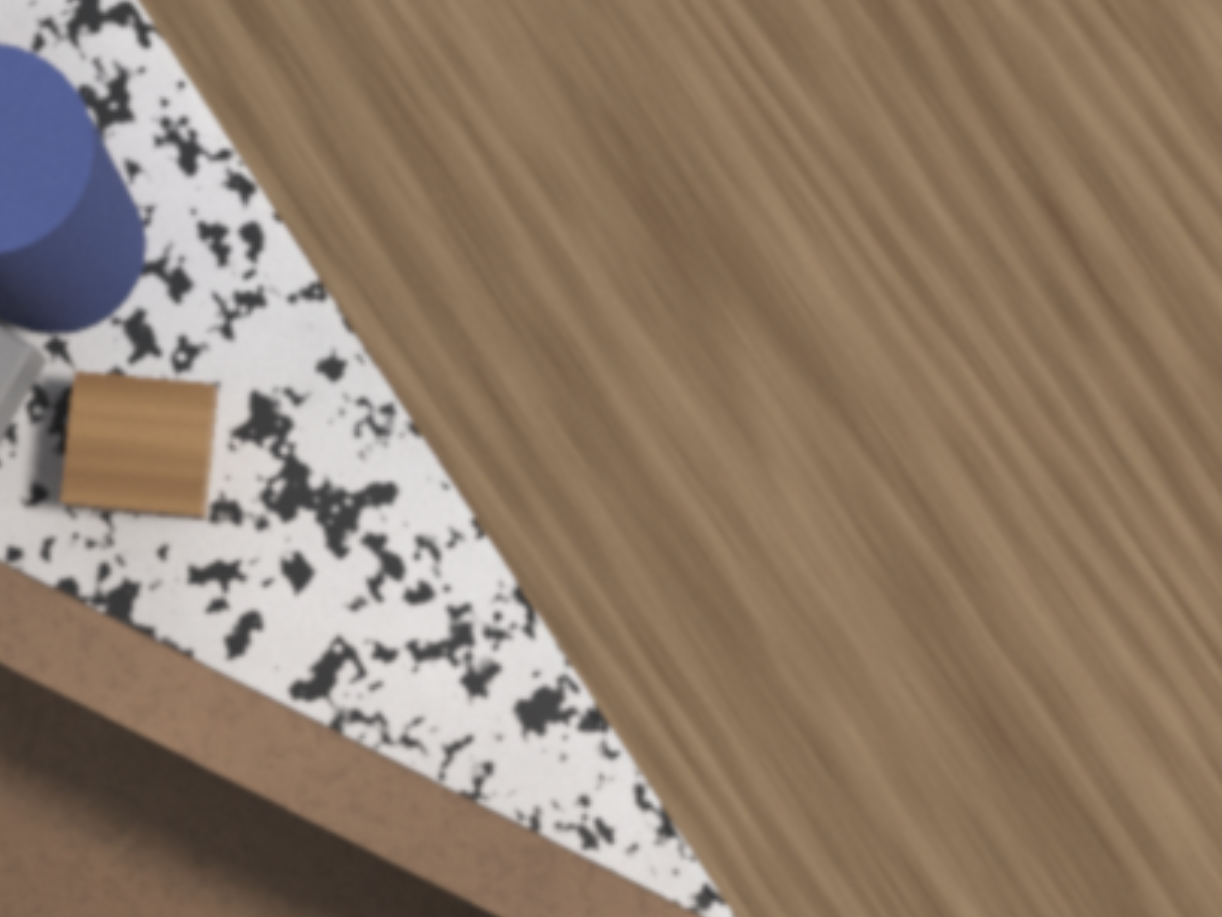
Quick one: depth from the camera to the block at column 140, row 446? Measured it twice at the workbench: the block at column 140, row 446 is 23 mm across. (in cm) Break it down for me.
Actual size ≈ 2.3 cm (your figure)
Edges: (69, 439), (211, 452)
Apparent size = √((211 − 69)² + (452 − 439)²) = 143 px
Focal length ≈ 2940 px
Depth = focal length × actual size ÷ apparent size = 2940 × 2.3 ÷ 143 = 47.3 cm
